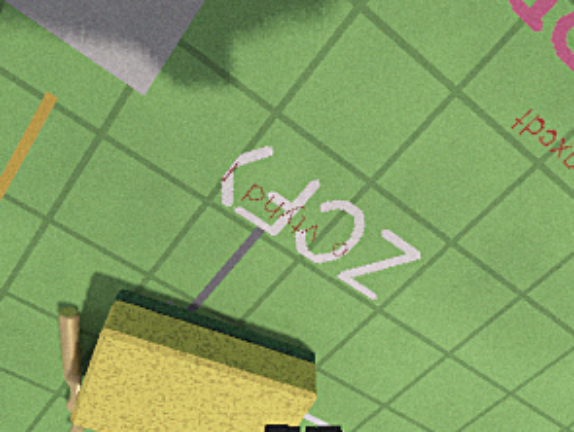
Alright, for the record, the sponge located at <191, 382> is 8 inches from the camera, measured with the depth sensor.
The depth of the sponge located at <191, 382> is 8 inches.
